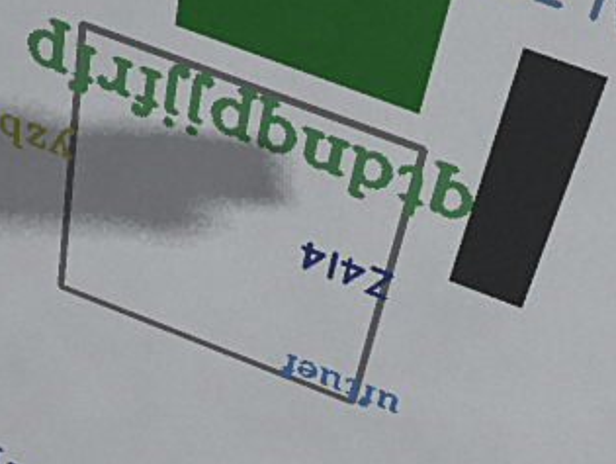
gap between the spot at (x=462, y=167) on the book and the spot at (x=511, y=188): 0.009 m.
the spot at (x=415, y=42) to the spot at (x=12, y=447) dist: 0.145 m
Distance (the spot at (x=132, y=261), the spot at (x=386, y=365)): 0.054 m
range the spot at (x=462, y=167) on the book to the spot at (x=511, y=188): 0.009 m
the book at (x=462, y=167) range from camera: 0.193 m
